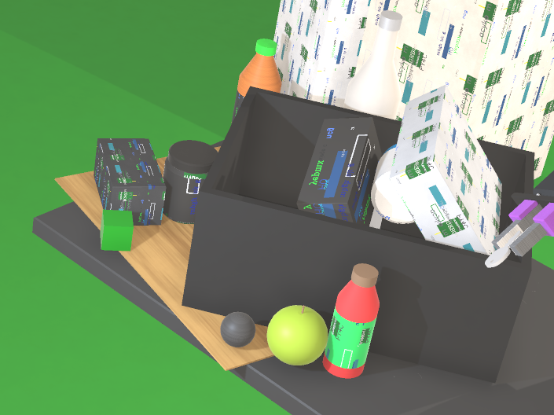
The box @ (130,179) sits 174 centimetres from the camera.
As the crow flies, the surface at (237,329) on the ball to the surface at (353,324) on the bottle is 14 centimetres.
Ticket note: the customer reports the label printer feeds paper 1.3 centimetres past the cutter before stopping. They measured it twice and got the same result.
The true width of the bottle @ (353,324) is 5 centimetres.
